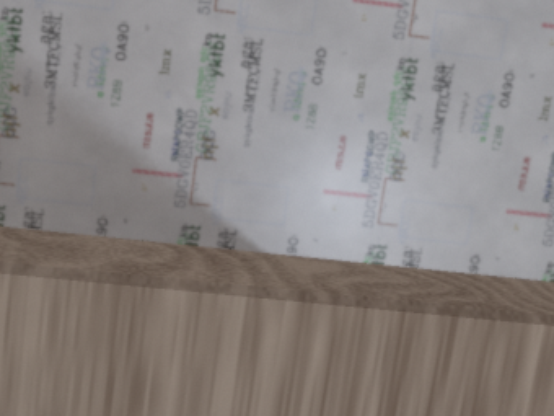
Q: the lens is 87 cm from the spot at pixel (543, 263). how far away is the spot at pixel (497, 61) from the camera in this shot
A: 81.3 cm.
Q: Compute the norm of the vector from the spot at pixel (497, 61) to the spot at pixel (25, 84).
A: Straight line: 40.4 cm.
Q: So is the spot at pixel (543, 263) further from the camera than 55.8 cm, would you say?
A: Yes.
